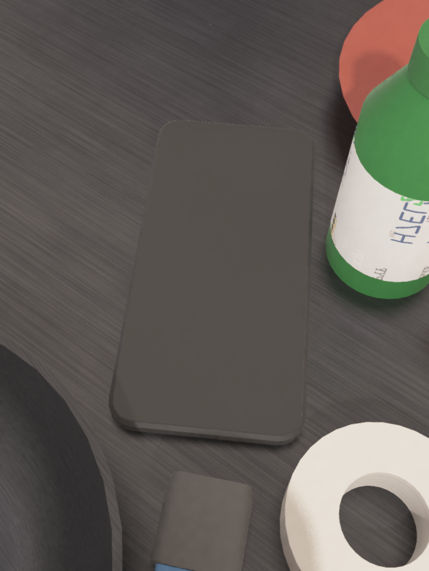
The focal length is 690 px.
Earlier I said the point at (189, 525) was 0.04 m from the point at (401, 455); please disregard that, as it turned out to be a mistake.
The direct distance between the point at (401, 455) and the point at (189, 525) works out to 0.08 m.
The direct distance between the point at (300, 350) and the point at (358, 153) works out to 0.08 m.
